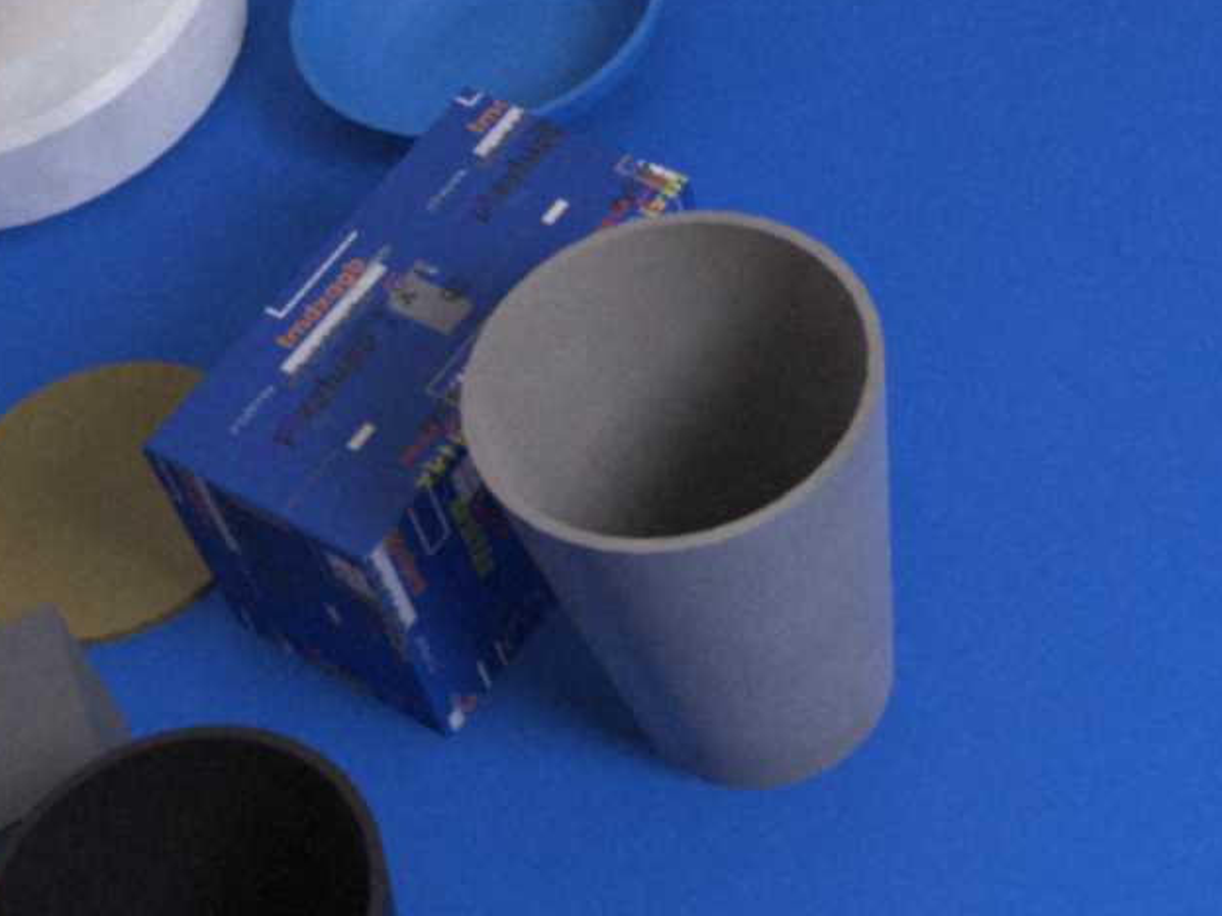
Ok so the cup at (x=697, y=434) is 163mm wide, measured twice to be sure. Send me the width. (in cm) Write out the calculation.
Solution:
Real size = 16.3 cm (from the question)
So the width is 16.3 cm.
